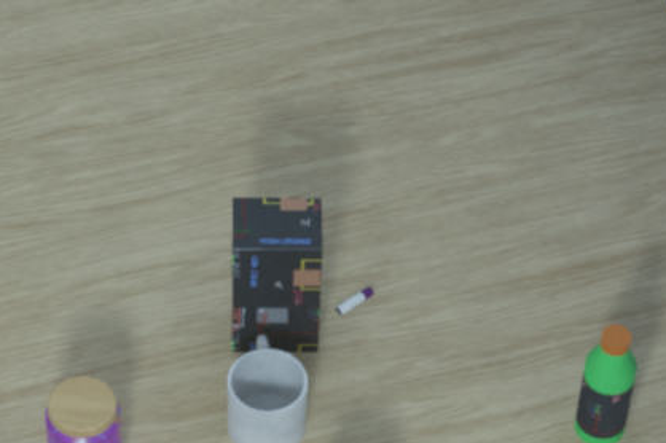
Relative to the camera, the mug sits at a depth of 2.9 metres.
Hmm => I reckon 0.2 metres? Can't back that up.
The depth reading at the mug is 2.9 metres.
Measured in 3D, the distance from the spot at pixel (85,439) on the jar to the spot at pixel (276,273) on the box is 0.3 metres.
